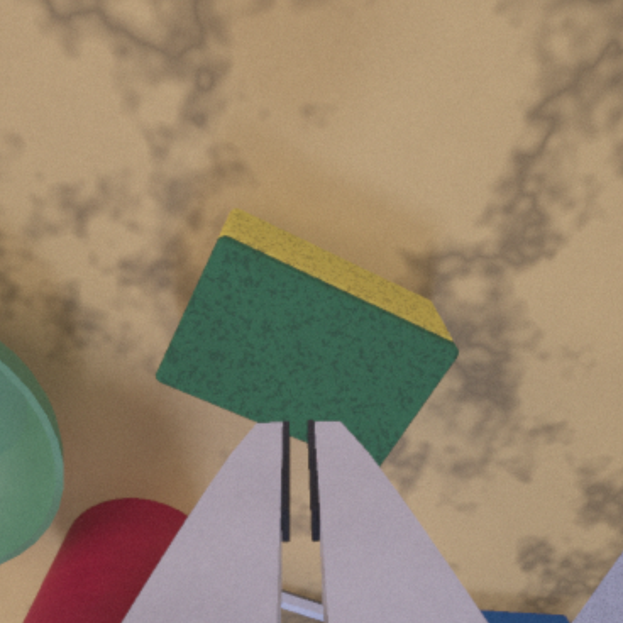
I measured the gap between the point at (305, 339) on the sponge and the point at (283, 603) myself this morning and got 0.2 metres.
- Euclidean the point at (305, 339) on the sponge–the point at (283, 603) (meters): 0.2
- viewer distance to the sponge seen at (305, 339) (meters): 0.208
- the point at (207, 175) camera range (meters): 0.229
